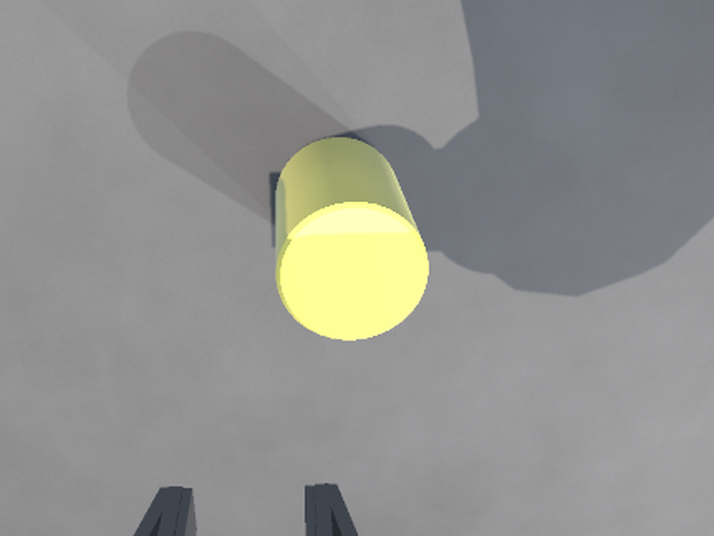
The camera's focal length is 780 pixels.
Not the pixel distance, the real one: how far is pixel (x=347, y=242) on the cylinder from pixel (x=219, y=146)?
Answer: 0.069 metres
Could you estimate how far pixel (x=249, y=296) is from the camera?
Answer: 0.264 metres
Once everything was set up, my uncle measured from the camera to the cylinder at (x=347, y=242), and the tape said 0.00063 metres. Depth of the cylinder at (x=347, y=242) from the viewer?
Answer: I think there's been a mix-up: it looks like 0.194 metres, not 0.00063 metres.
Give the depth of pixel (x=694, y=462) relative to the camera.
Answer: 0.313 metres
